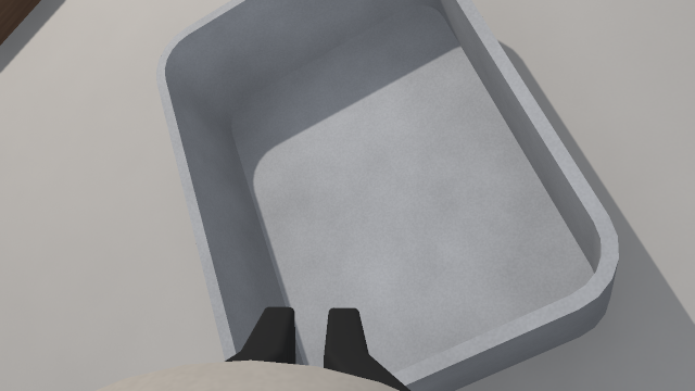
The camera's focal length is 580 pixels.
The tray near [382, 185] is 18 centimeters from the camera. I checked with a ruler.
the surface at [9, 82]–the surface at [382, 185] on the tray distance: 20 centimeters
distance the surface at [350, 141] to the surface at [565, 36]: 7 centimeters
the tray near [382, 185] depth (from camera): 18 centimeters
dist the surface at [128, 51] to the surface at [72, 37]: 4 centimeters
